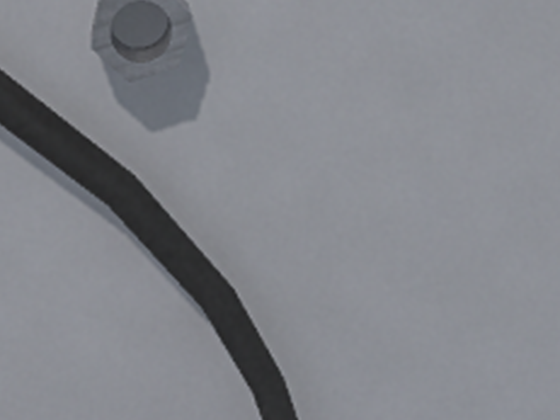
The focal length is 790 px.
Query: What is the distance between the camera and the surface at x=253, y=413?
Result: The camera is 160mm from the surface at x=253, y=413.
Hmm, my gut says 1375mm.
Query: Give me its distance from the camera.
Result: The camera is 160mm from the surface at x=253, y=413.
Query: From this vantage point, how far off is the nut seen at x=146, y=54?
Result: I'd say 116mm.
